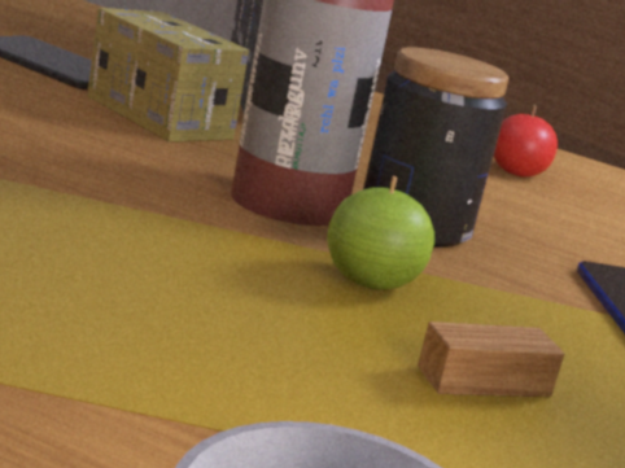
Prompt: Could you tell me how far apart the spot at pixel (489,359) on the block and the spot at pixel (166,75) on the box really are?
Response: ~44 cm

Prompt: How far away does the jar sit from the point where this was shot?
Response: ~78.1 cm

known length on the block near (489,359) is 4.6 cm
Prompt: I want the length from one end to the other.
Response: 4.6 cm

